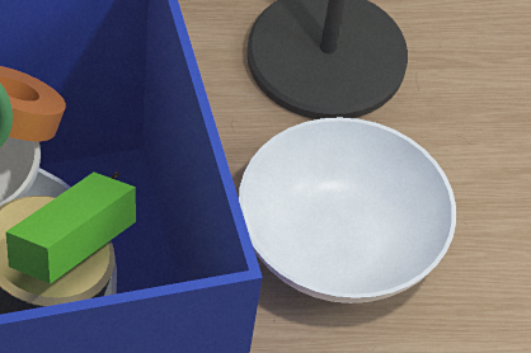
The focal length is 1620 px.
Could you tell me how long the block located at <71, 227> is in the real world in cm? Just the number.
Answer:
9.2
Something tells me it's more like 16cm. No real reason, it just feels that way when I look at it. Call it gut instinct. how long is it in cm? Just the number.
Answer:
9.2
